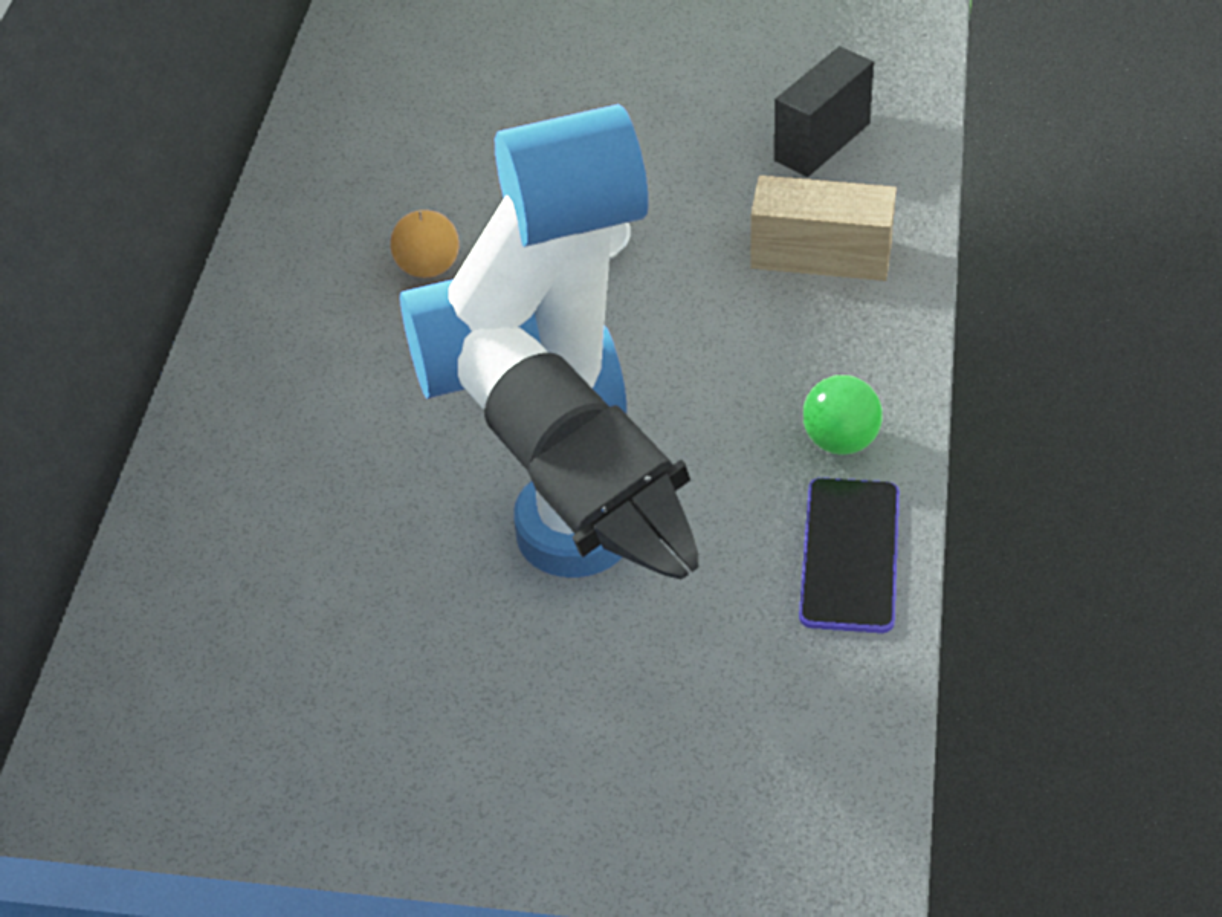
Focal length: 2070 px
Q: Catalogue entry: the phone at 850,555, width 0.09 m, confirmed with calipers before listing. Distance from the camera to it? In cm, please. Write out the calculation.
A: Actual size ≈ 9.0 cm (as stated)
Endpoints: (804, 552), (896, 558)
Size in pixels = √((896 - 804)² + (558 - 552)²) = 92 px
Depth = focal length × actual size / size in pixels = 2070 × 9.0 / 92 = 202.5 cm
